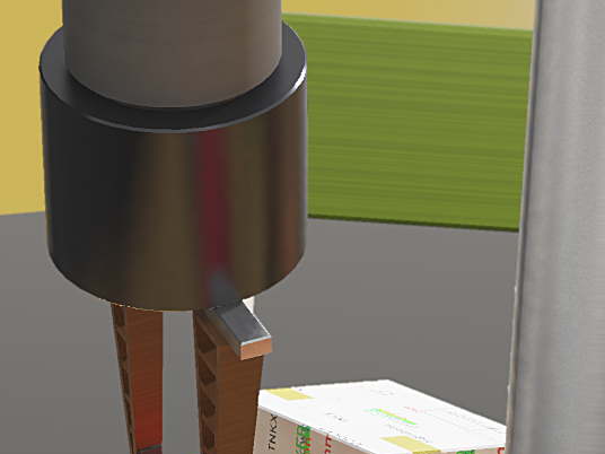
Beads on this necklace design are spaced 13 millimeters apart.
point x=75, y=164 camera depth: 1086 millimeters
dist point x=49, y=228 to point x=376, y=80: 2051 millimeters
